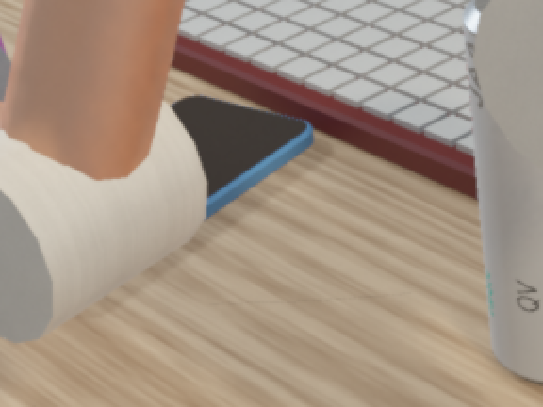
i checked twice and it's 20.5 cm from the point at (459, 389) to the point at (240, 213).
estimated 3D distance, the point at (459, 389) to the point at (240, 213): 20.5 cm
